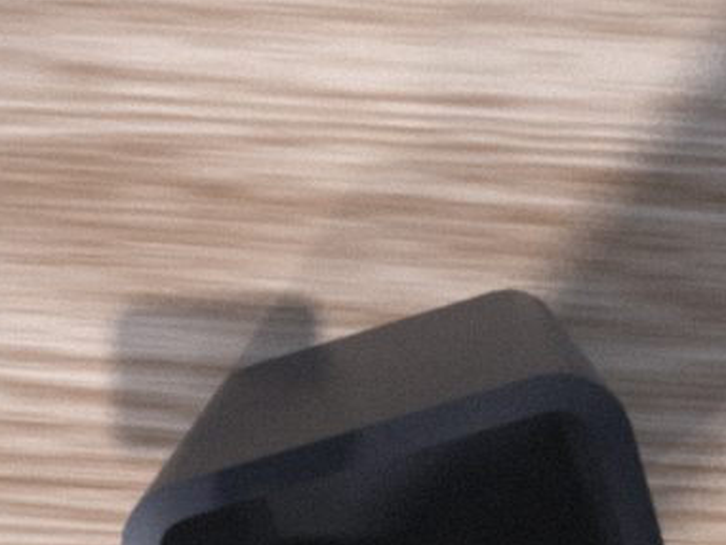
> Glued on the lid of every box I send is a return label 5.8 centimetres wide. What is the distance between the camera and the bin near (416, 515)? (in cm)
22.8 centimetres
